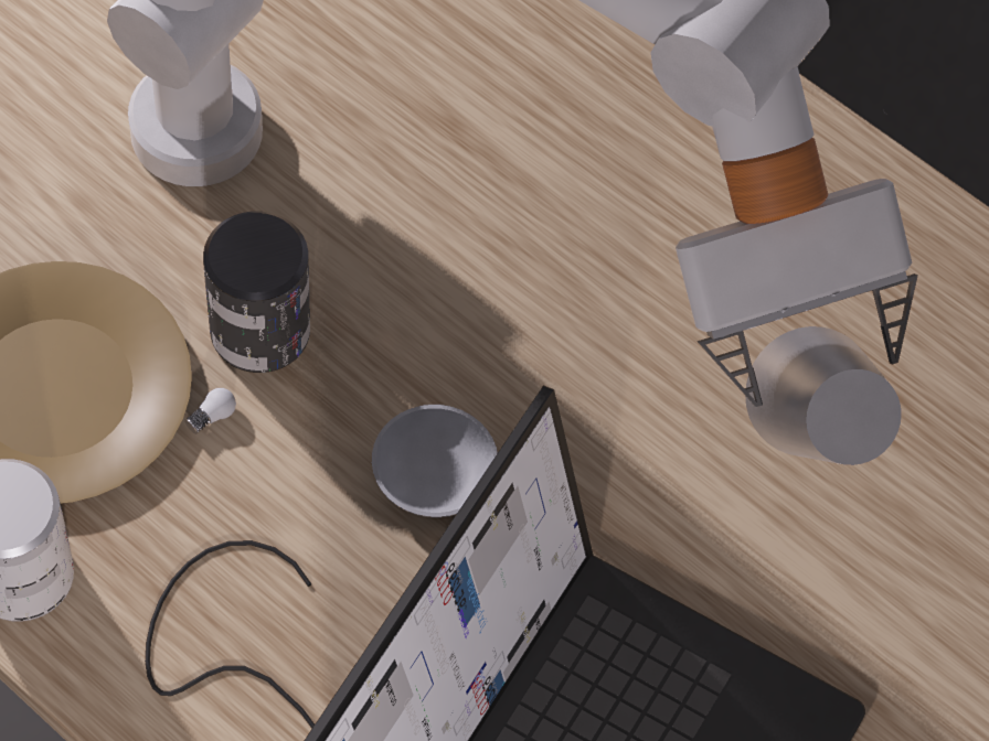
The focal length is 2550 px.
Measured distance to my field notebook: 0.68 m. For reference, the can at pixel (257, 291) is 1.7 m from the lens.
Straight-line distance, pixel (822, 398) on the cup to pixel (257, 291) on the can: 0.4 m.
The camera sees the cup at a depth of 1.5 m.
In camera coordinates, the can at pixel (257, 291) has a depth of 1.7 m.
